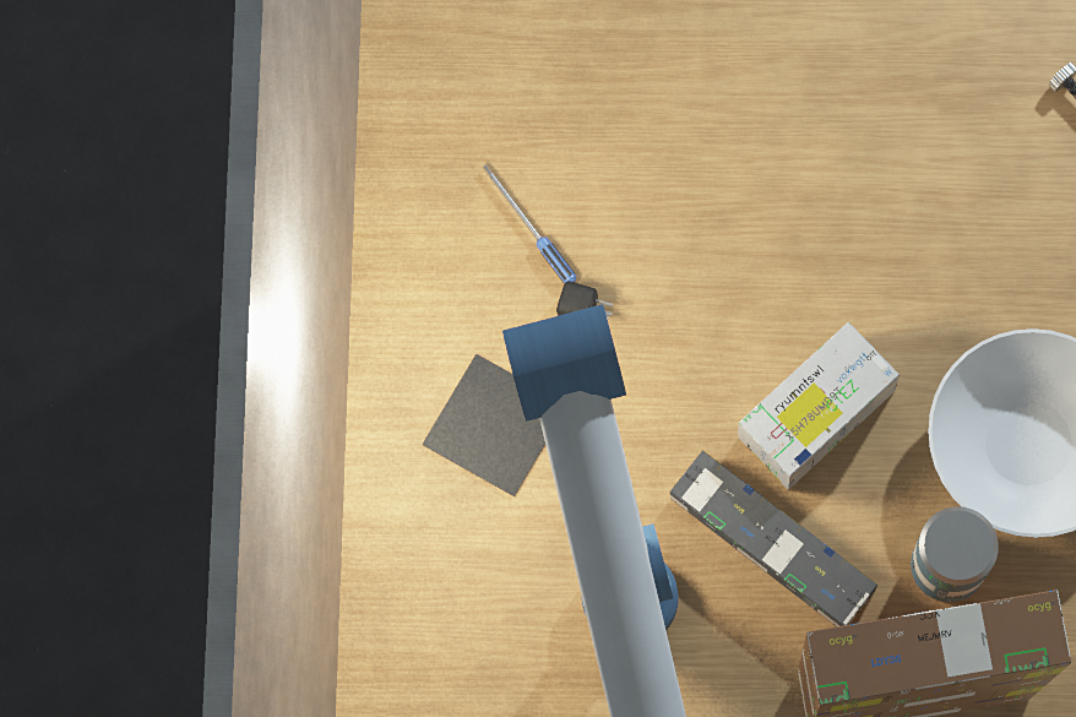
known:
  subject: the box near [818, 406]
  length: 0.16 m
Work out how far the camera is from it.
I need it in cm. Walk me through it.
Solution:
True size ~ 16.0 cm (as stated)
Edges: (760, 459), (876, 351)
Size in the image = sqrt((876 - 760)**2 + (459 - 351)**2) = 158 px
Focal length ~ 2780 px
Depth = focal length * true size / size in the image = 2780 * 16.0 / 158 = 281.5 cm
